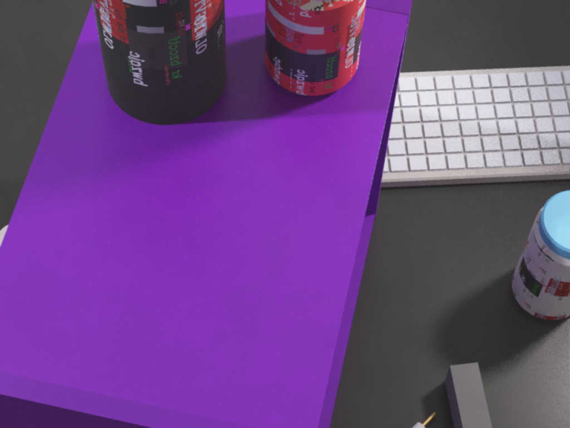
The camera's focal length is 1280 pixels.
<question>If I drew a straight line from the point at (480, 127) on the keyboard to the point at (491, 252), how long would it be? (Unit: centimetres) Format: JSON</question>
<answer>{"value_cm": 13.5}</answer>
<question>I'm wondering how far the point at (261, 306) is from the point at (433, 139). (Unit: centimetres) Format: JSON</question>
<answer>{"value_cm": 47.8}</answer>
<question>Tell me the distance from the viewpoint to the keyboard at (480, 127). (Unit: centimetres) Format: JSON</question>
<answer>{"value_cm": 128.3}</answer>
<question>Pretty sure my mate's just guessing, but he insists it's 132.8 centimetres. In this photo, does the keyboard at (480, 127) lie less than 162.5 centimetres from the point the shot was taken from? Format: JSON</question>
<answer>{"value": true}</answer>
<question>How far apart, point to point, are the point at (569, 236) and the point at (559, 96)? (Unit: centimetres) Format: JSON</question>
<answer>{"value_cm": 25.7}</answer>
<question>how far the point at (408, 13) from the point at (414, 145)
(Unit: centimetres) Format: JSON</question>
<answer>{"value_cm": 31.5}</answer>
